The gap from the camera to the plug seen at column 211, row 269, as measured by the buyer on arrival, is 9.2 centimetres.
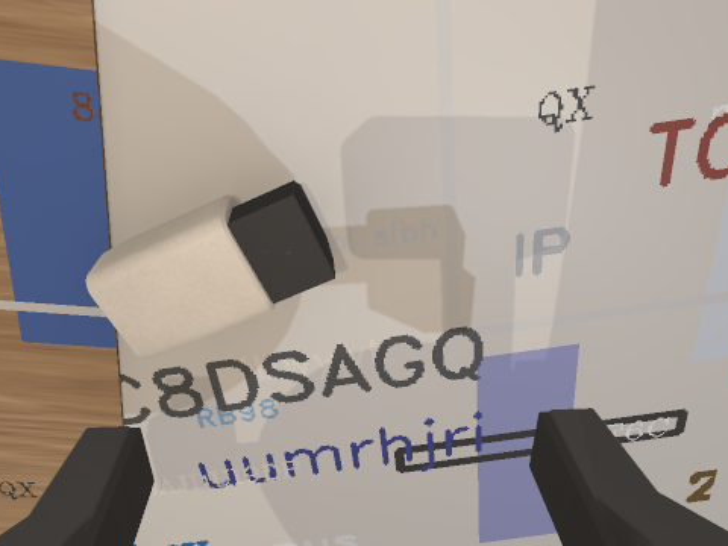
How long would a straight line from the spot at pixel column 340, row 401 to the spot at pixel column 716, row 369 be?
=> 8.8 centimetres
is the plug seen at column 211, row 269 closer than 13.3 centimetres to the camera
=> yep
